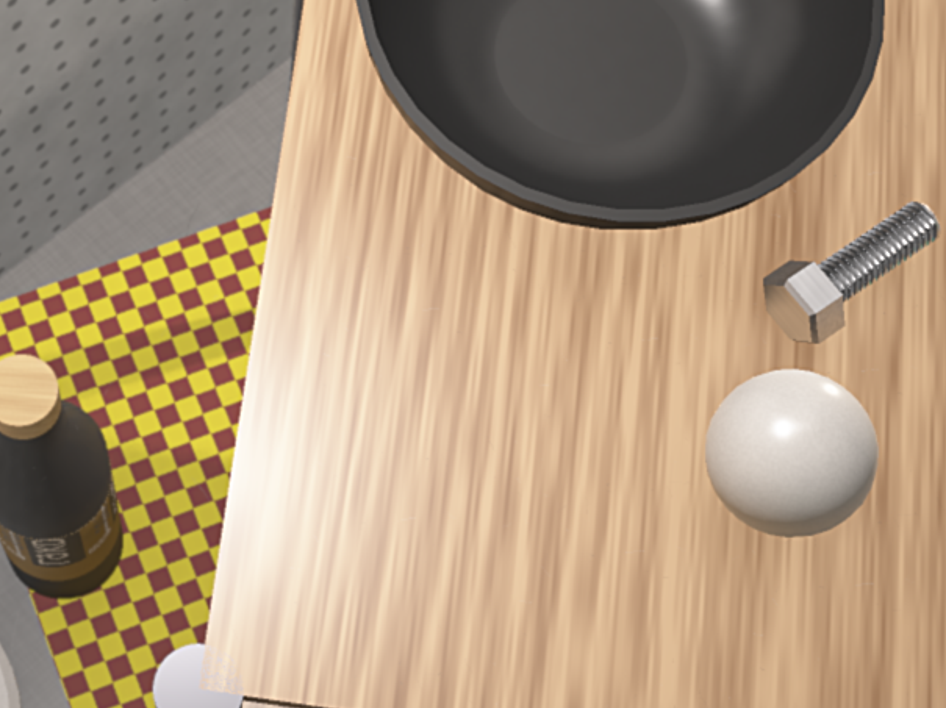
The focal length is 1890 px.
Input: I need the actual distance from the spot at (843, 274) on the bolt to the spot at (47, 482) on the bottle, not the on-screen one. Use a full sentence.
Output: Between the spot at (843, 274) on the bolt and the spot at (47, 482) on the bottle, the distance is 41.6 cm.
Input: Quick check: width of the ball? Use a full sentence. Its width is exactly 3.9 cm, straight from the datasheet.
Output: The ball has a width of 3.9 cm.
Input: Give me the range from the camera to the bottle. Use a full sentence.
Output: In camera coordinates, the bottle has a depth of 81.2 cm.
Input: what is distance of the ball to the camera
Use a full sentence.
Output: The range from the camera to the ball is 43.3 cm.
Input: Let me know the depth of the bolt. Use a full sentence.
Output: Seen from the camera, the bolt lies at a depth of 47.7 cm.
